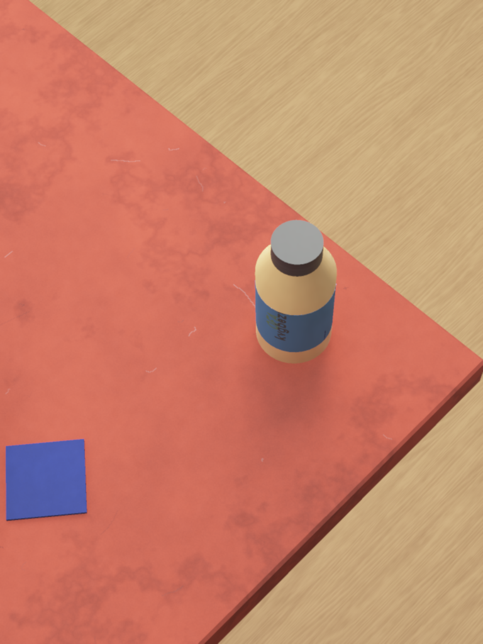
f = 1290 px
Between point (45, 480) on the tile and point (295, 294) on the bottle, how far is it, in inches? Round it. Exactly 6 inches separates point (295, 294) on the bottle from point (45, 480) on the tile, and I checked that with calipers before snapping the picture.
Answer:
6 inches
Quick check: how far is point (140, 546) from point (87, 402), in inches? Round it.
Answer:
about 3 inches
